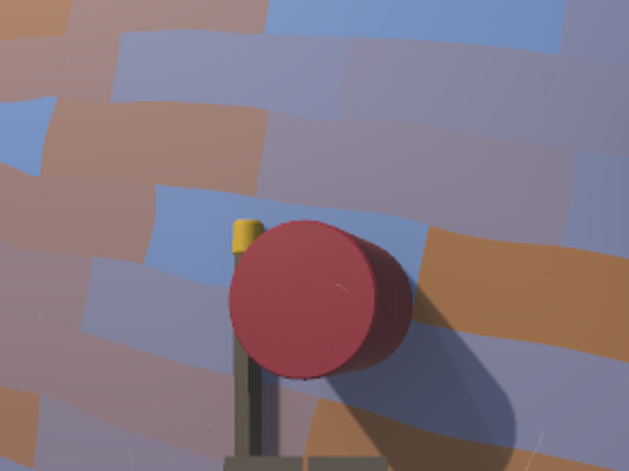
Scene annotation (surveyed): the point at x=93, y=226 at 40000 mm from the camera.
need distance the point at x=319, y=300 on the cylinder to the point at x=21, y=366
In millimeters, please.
154 mm
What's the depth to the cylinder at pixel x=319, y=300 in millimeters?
168 mm
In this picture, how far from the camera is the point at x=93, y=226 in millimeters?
That 40000 mm doesn't fit this picture. I'd estimate 249 mm.
